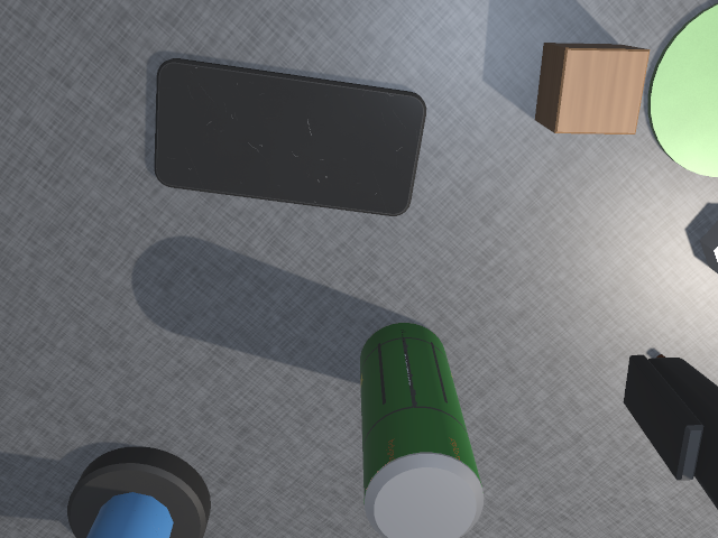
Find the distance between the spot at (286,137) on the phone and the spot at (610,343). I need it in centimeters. Estimated: 23.4 cm.
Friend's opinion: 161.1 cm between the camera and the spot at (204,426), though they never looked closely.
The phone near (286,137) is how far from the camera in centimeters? I'd say 35.9 cm.
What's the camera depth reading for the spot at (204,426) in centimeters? 43.7 cm or so.
